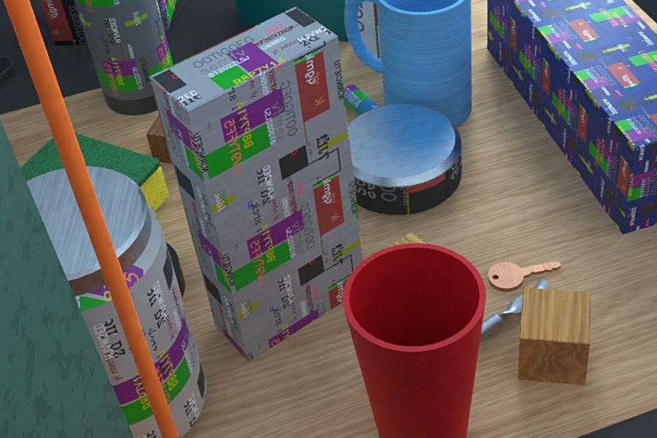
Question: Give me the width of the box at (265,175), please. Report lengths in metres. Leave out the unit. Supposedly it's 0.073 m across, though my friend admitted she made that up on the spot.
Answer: 0.095

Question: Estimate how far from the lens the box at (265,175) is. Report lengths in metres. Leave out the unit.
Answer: 0.542

